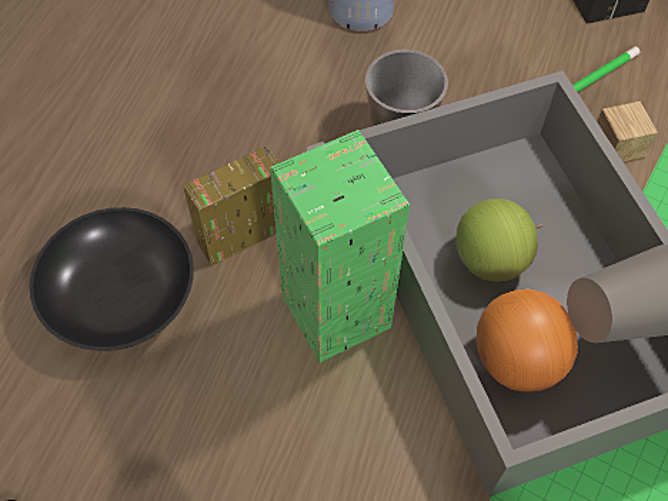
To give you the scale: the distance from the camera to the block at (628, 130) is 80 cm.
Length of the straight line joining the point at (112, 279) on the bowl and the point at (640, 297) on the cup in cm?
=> 43.1cm
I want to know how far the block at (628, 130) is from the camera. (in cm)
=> The camera is 80cm from the block at (628, 130).
